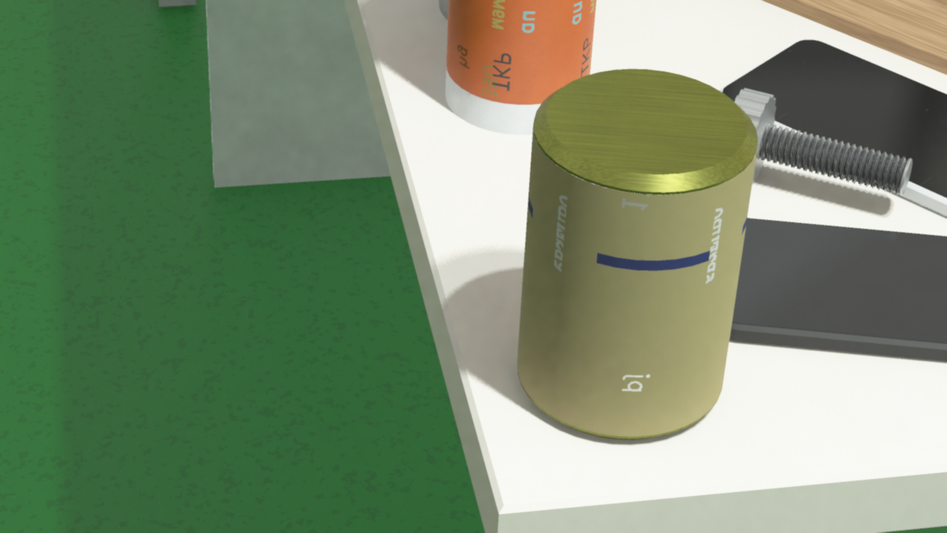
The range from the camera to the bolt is 0.81 m.
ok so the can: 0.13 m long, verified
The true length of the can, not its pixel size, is 0.13 m.
